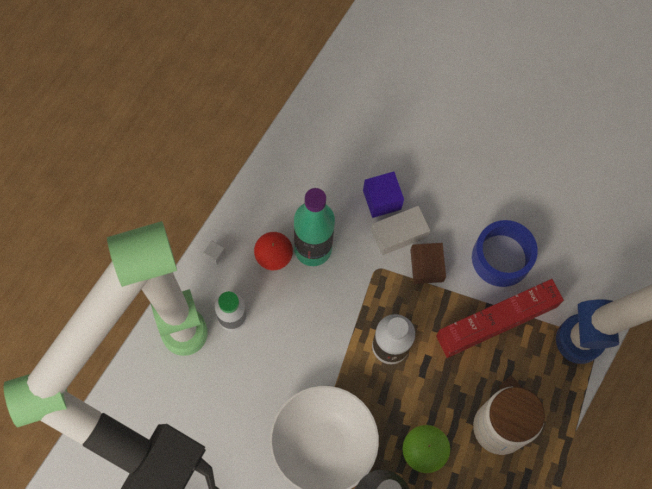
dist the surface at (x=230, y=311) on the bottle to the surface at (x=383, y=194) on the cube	309 mm
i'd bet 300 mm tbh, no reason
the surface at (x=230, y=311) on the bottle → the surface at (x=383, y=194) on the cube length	309 mm
